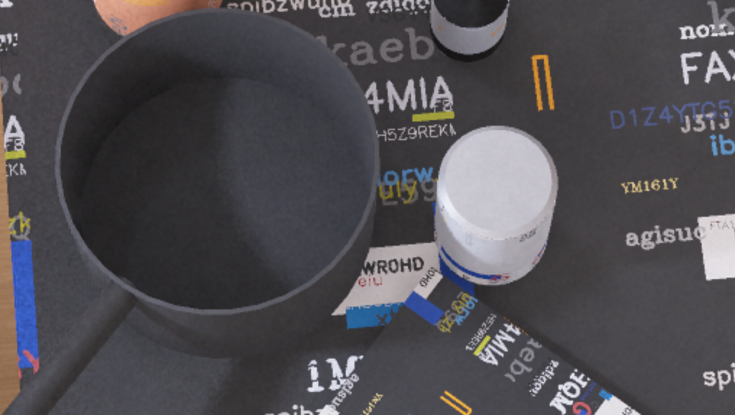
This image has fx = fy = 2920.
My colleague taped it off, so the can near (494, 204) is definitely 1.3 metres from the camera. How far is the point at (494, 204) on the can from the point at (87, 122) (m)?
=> 0.2
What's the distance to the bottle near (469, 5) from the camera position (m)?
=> 1.3
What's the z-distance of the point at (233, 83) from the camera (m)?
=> 1.4
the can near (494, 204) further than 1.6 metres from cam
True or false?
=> False
